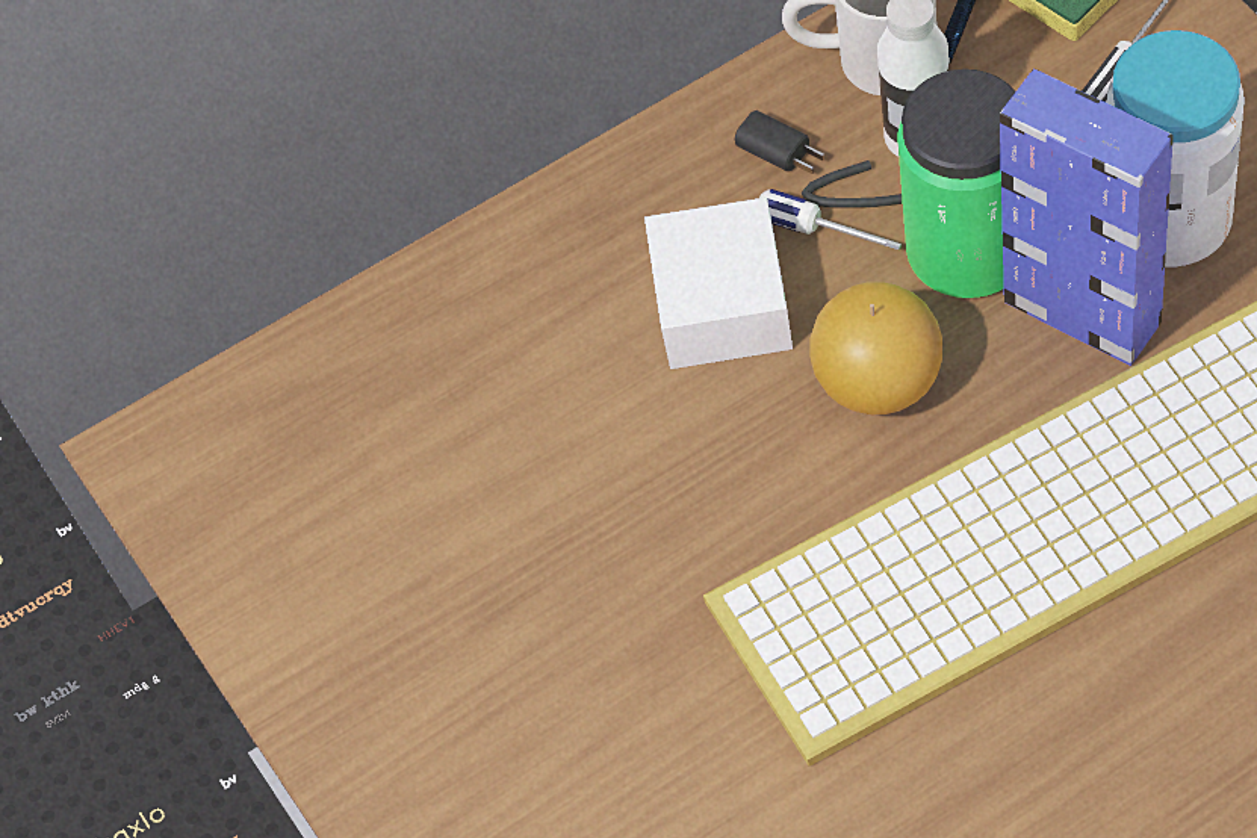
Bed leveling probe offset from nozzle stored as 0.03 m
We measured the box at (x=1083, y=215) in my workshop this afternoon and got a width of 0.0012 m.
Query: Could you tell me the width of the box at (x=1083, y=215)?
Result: It looks closer to 0.11 m, so I'd double-check that 0.0012 m.
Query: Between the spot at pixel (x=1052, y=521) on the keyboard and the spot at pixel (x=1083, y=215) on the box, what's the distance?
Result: 0.19 m
